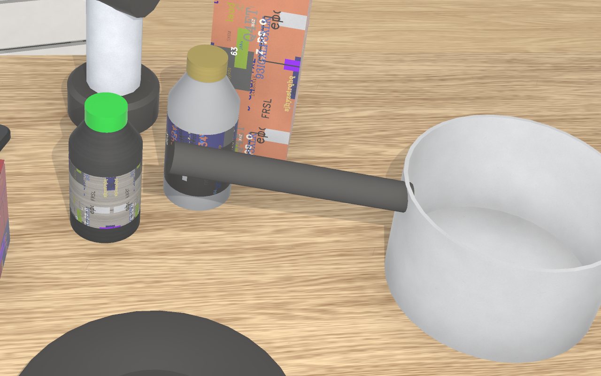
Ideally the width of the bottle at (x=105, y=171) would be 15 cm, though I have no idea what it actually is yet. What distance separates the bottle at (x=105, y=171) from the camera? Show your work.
Actual span ~ 5.2 cm
Endpoints: (69, 167), (142, 167)
Span in pixels = 142 - 69 = 73 px
Focal length ~ 1090 px
Depth = focal length * actual span / span in pixels = 1090 * 5.2 / 73 = 77.6 cm
